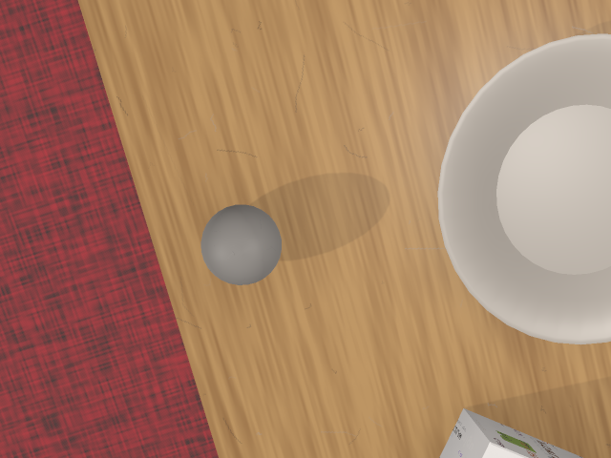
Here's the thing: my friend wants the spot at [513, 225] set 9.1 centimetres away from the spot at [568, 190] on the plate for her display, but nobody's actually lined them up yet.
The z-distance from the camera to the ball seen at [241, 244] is 39.9 centimetres.
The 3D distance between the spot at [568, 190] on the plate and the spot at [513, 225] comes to 3.6 centimetres.
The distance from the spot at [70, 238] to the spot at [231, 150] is 10.1 centimetres.
